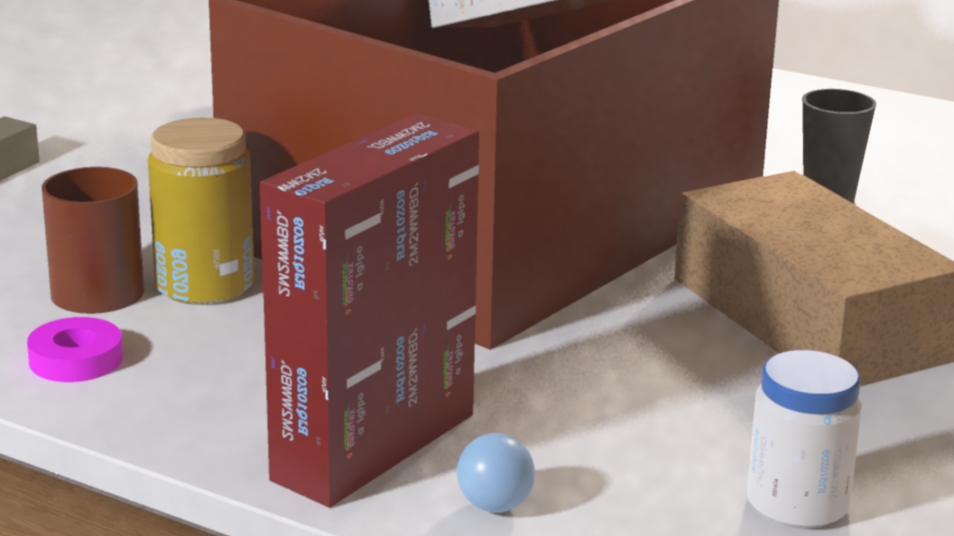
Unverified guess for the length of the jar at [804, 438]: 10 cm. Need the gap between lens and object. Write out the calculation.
Real size: about 11.4 cm
Edge pixels: (796, 527), (813, 351)
Size in pixels = sqrt((813 - 796)^2 + (527 - 351)^2) = 177 px
Focal length: about 1870 px
Depth = focal length * real size / size in pixels = 1870 * 11.4 / 177 = 120.4 cm
